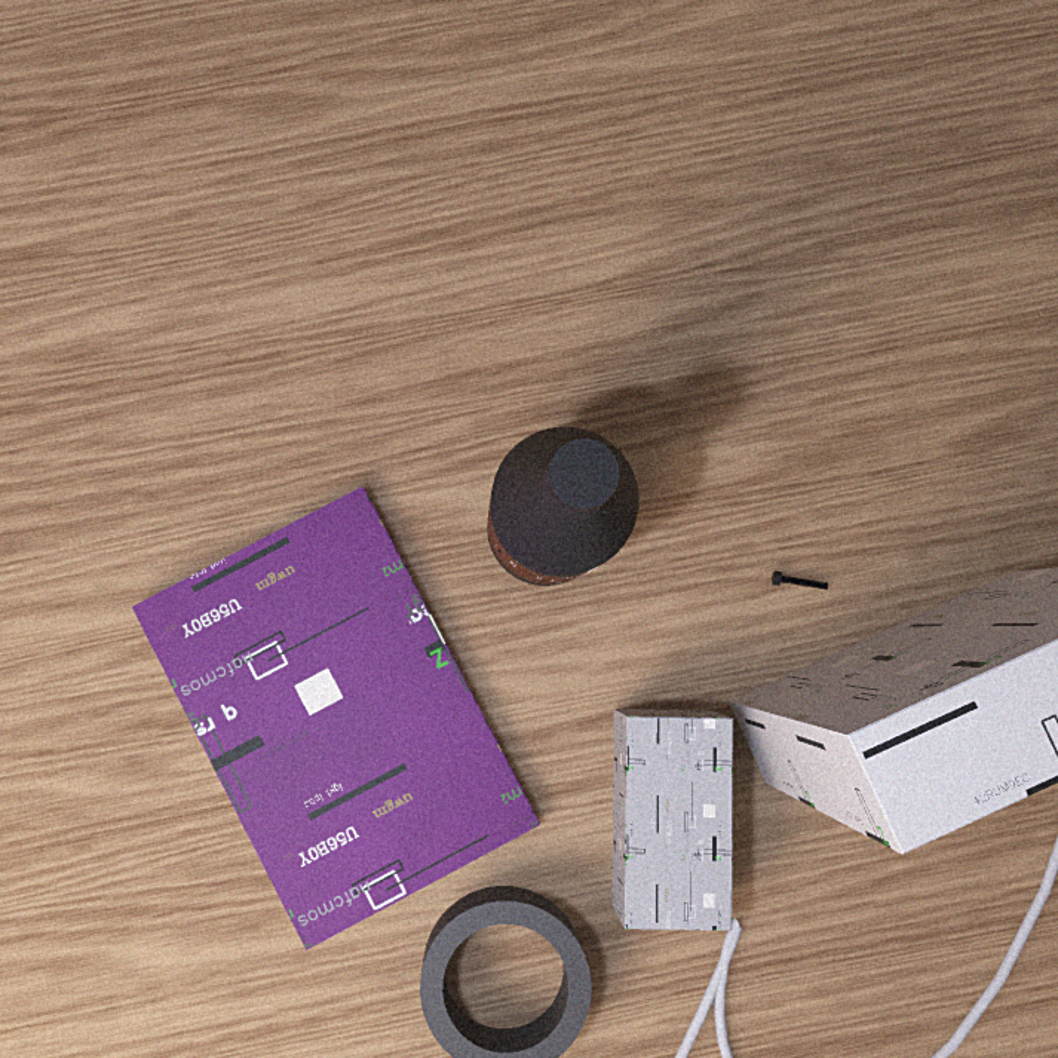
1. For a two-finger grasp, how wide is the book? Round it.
7 inches
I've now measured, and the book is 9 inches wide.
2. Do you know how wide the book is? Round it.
9 inches
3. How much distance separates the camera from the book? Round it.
45 inches
